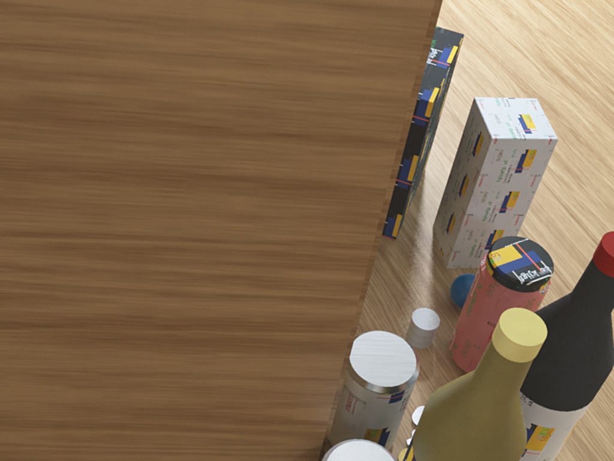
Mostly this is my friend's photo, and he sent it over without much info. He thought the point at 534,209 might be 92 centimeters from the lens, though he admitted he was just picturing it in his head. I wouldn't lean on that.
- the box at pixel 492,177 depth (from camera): 86 centimeters
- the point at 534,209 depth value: 105 centimeters
